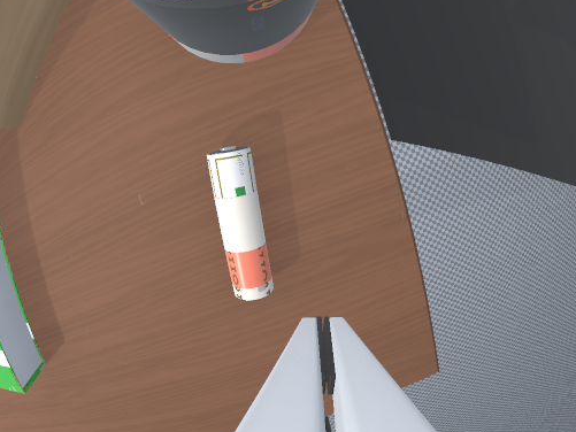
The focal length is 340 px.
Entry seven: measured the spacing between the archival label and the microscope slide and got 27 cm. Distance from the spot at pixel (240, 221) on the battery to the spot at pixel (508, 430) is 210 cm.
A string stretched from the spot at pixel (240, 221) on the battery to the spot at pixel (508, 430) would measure 210 cm.
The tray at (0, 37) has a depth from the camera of 8 cm.
